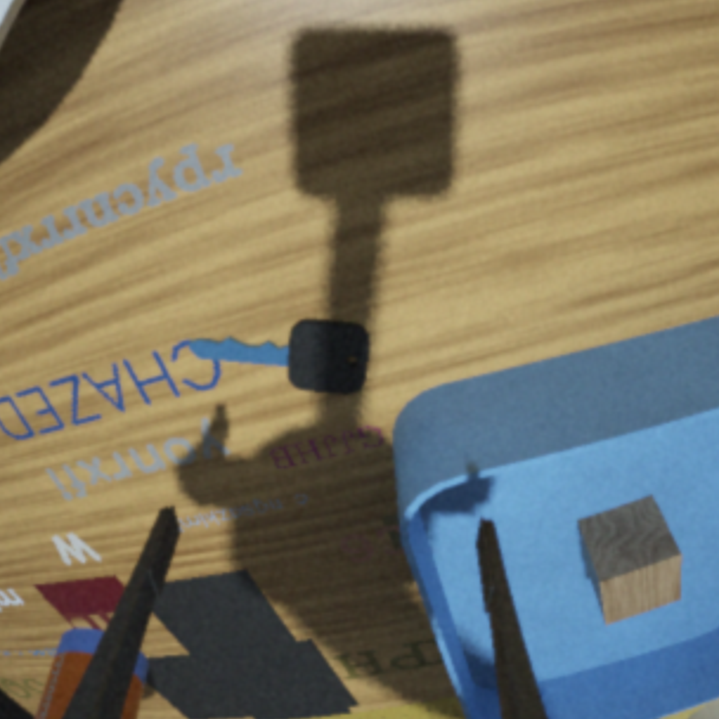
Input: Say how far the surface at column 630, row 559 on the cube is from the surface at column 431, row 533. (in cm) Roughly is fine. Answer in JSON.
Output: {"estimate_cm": 8}
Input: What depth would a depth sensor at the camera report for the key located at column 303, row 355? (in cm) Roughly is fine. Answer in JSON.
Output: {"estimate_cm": 19}
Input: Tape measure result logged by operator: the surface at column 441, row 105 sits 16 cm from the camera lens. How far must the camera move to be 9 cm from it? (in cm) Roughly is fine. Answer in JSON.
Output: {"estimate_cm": 7}
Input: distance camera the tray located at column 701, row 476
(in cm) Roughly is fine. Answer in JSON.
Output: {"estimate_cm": 23}
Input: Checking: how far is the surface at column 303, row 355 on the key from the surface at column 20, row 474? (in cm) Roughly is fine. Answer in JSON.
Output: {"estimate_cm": 14}
